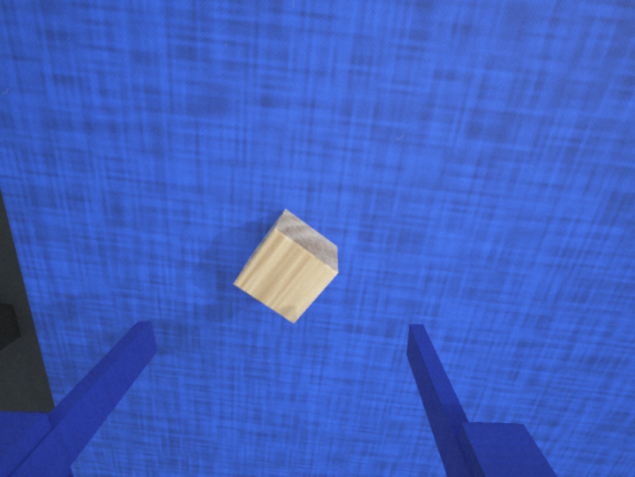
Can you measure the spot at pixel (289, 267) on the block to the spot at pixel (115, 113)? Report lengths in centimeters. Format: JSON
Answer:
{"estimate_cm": 14.9}
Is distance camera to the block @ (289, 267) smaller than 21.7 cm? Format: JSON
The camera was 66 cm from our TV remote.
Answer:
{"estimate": true}
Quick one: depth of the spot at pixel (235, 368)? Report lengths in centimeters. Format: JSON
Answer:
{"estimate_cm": 26.2}
